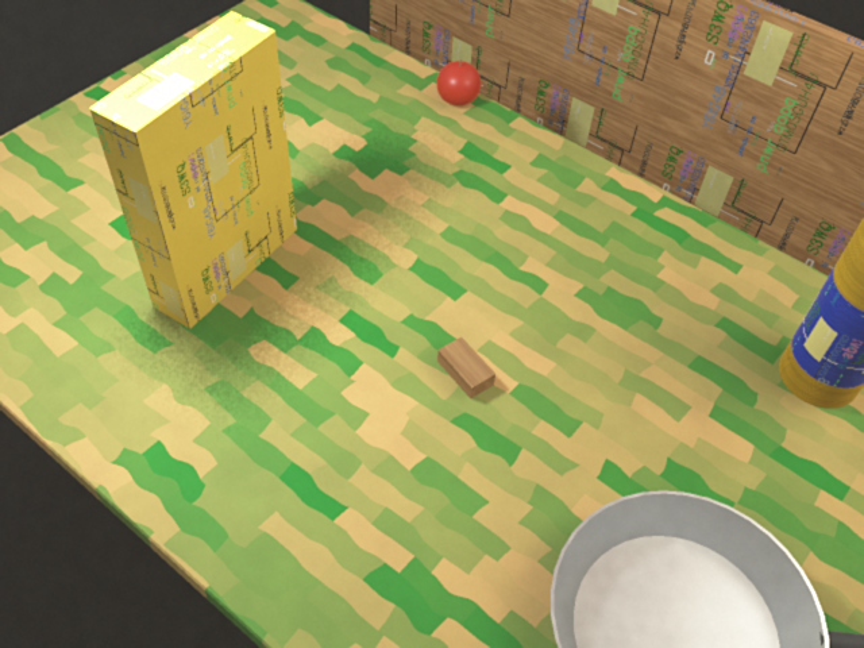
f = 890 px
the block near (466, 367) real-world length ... 6.3 cm
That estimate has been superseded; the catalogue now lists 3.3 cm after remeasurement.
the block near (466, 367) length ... 3.3 cm
